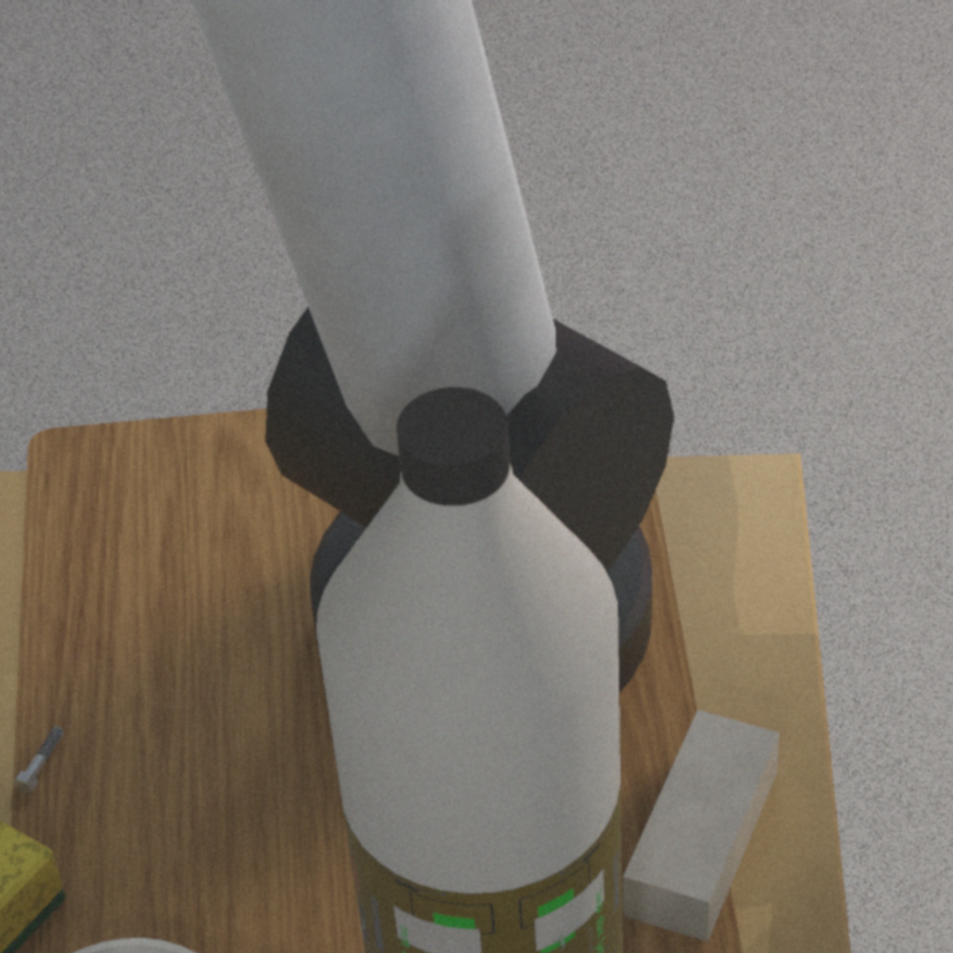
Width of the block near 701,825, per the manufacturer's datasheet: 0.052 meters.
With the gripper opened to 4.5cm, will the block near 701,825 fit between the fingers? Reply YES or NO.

NO

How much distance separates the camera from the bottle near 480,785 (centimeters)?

about 100cm

